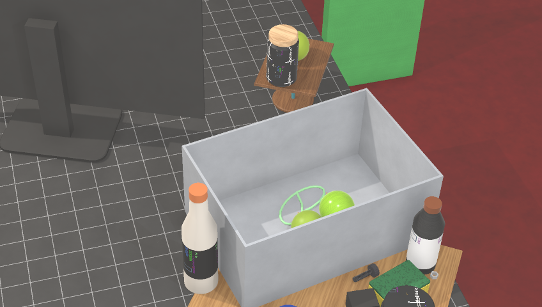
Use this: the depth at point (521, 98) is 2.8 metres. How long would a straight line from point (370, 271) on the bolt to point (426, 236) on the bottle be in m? approx. 0.1 metres
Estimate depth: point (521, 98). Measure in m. 2.8 metres
